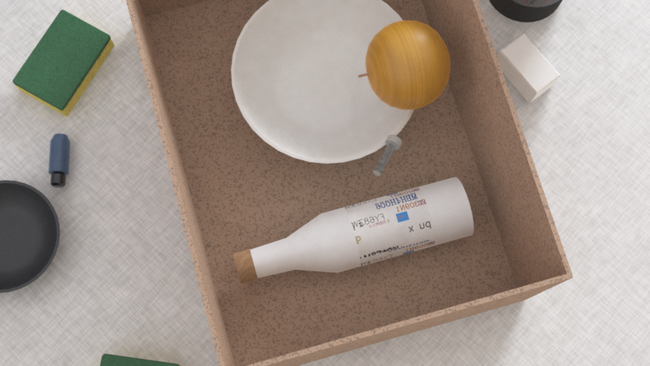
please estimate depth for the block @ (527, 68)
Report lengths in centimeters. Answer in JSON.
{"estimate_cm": 97.1}
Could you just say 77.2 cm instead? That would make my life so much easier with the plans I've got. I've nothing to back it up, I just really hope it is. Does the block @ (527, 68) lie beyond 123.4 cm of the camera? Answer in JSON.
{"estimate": false}
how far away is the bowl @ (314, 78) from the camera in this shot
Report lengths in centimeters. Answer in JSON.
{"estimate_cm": 98.9}
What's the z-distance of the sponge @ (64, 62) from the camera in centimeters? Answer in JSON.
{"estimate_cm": 96.3}
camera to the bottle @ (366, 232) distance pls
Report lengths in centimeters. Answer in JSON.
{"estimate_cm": 89.5}
